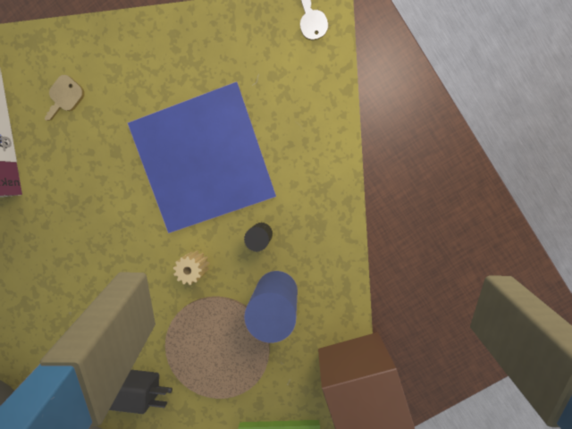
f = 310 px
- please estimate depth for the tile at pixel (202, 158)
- about 27.7 cm
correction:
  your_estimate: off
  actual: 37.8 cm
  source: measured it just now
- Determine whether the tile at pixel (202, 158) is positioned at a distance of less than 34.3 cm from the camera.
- no
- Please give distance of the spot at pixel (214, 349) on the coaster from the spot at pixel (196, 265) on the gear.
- about 12.1 cm
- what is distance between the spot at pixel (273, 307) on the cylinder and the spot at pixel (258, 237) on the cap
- about 7.8 cm
